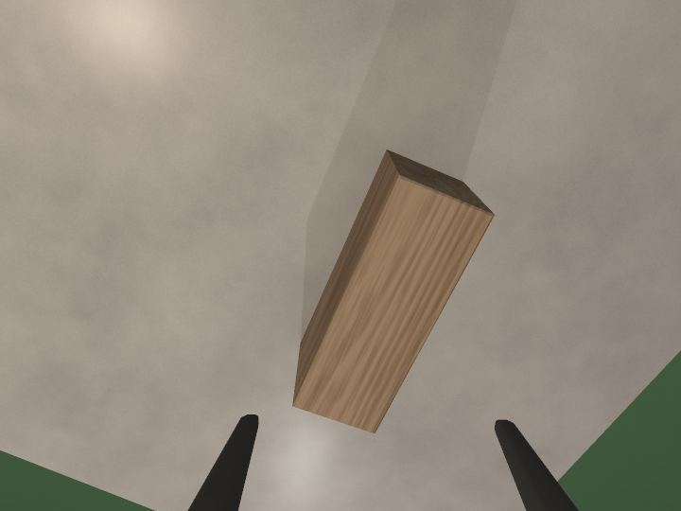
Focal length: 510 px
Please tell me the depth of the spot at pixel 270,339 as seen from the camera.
about 28.1 cm

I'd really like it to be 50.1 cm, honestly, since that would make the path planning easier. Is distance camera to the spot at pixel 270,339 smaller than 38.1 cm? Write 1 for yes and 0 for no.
1

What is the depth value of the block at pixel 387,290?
about 20.9 cm

